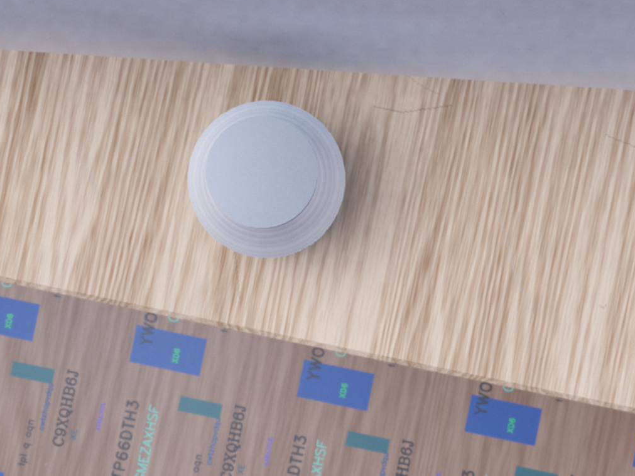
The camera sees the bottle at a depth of 0.39m.
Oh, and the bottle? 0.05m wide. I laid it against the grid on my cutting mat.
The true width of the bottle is 0.05m.
